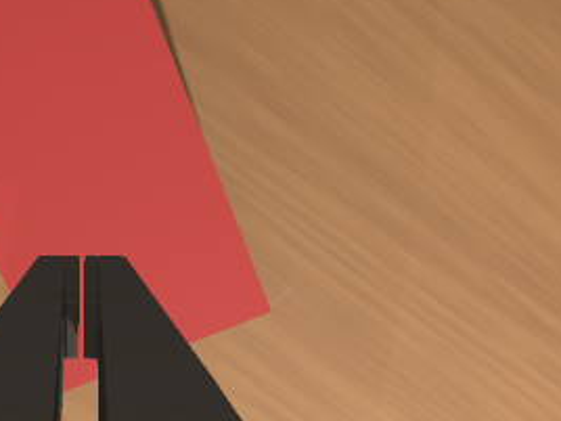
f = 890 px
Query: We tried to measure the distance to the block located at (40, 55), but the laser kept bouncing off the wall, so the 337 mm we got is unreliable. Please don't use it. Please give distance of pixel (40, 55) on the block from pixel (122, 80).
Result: 20 mm
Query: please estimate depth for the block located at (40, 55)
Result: 194 mm
